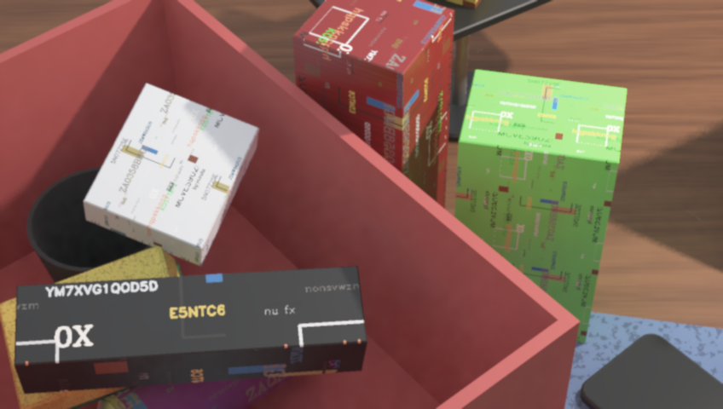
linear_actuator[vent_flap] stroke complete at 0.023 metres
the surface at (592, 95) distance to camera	0.766 metres.
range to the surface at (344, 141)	0.743 metres.
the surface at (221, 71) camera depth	0.835 metres.
